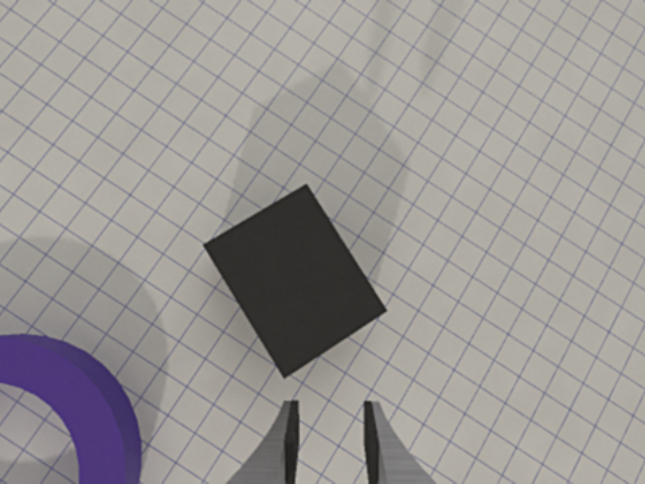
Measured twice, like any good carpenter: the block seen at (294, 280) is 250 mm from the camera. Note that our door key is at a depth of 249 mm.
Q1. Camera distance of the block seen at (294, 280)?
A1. 250 mm.

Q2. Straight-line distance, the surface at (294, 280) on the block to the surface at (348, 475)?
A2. 132 mm.

